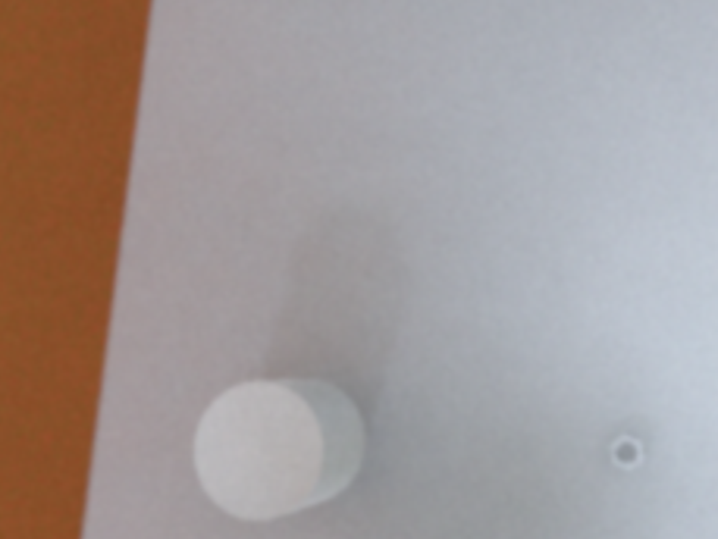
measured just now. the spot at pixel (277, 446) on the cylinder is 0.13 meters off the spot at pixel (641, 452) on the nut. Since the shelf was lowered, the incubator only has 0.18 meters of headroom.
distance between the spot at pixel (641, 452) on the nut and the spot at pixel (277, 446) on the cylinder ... 0.13 meters.
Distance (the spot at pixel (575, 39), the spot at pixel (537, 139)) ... 0.04 meters.
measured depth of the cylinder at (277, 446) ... 0.41 meters.
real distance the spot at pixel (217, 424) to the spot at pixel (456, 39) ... 0.17 meters.
